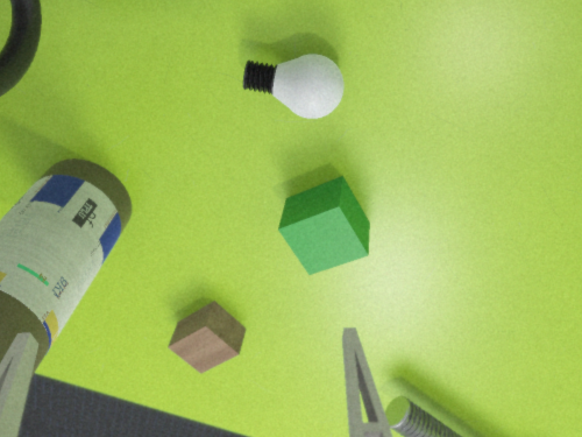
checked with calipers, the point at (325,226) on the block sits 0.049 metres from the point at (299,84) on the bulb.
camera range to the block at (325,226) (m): 0.186
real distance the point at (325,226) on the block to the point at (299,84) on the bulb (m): 0.049
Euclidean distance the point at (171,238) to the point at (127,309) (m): 0.051
